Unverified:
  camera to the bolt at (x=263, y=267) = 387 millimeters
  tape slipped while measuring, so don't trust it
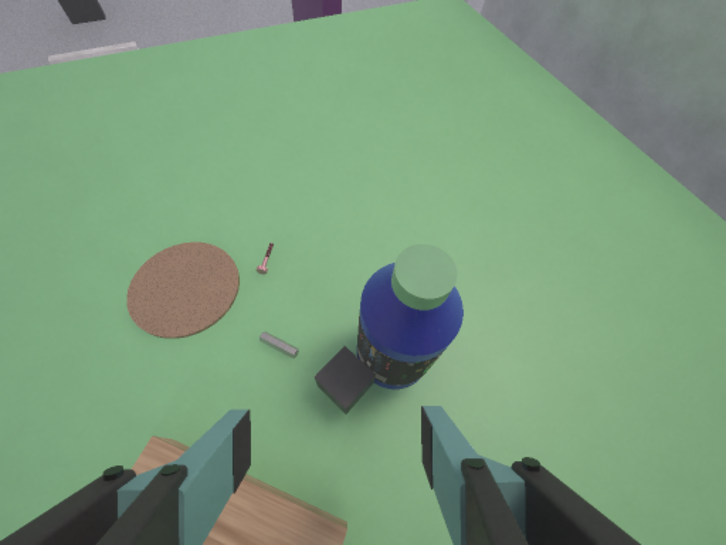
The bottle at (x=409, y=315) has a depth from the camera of 171 millimeters.
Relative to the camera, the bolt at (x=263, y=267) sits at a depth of 300 millimeters.
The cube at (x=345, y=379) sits 235 millimeters from the camera.
